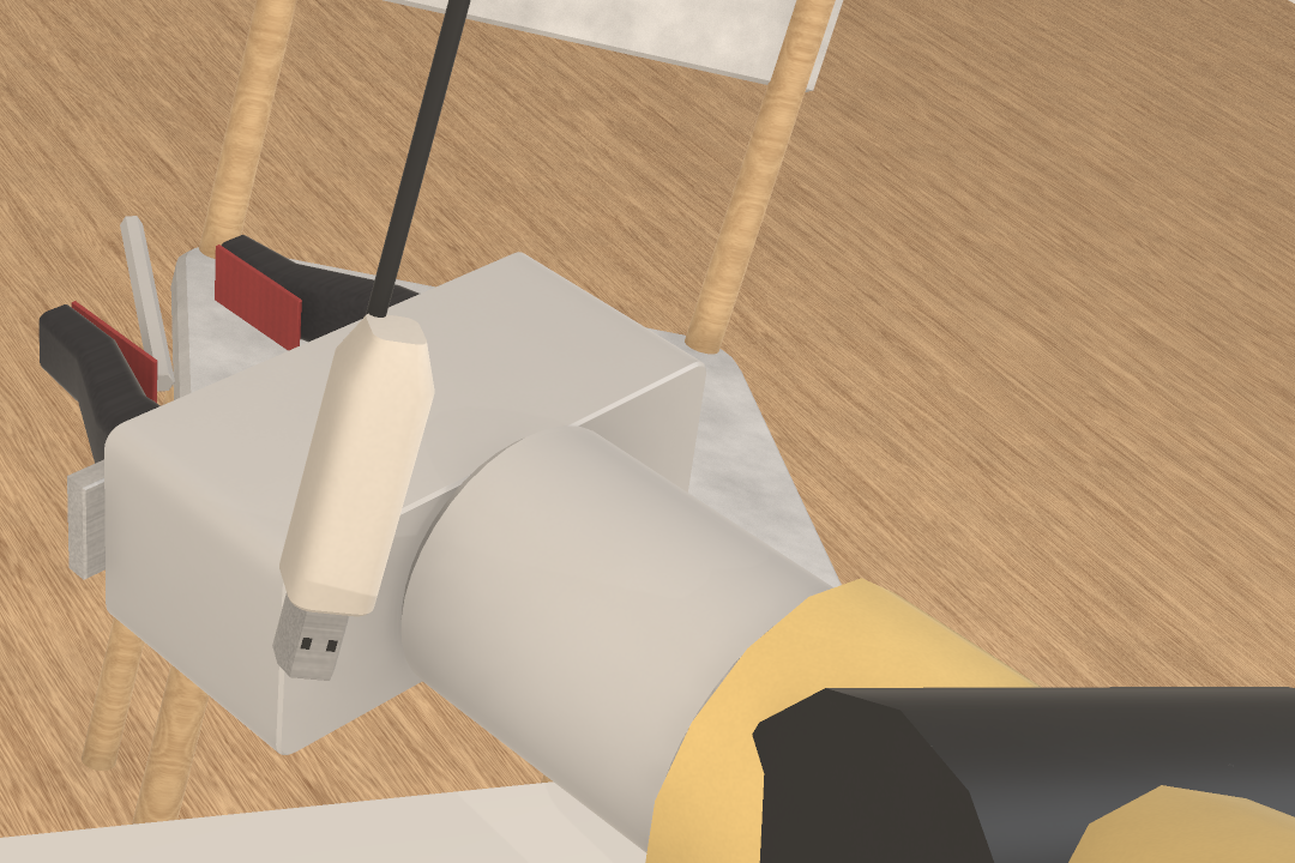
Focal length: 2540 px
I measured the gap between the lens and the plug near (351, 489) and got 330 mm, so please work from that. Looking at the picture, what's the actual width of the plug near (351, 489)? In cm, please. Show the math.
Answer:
Distance = 33.0 cm (given)
Opposite edges: (300, 484), (400, 511)
Span in pixels = √((400 - 300)² + (511 - 484)²) = 104 px
Actual span = distance × span in pixels / focal length = 33.0 × 104 / 2540 = 1.4 cm
